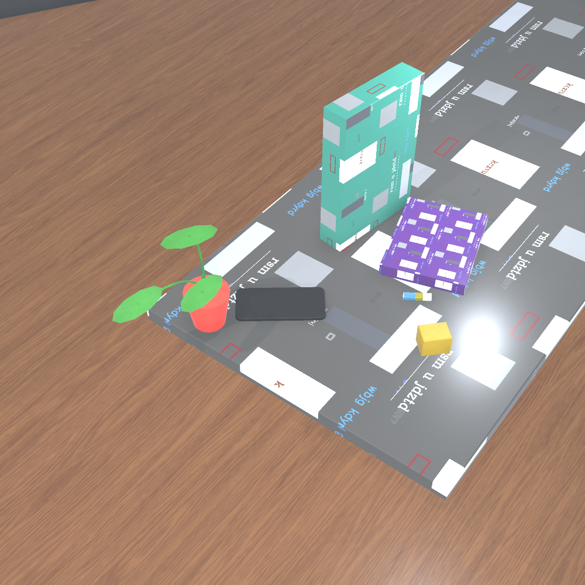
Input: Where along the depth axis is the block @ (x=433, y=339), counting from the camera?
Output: 144 cm
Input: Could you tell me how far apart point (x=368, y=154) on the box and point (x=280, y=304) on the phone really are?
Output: 31 cm
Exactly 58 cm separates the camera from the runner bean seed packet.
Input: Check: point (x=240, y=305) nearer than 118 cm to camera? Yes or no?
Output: No
